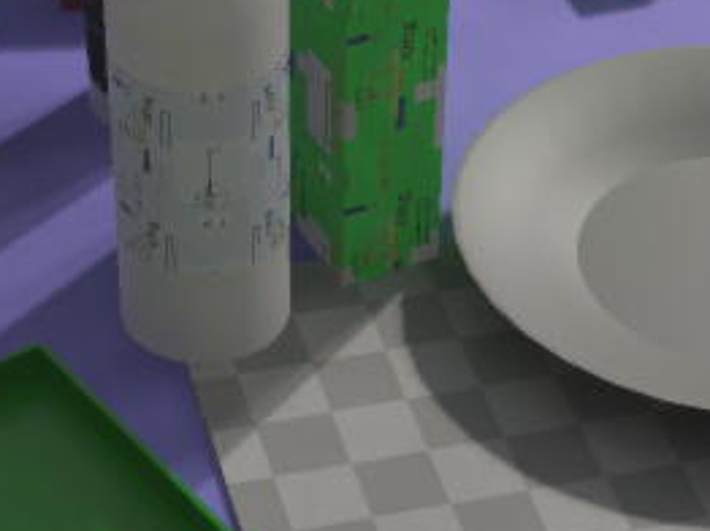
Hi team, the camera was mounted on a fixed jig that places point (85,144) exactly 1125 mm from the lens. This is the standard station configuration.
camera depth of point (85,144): 1125 mm
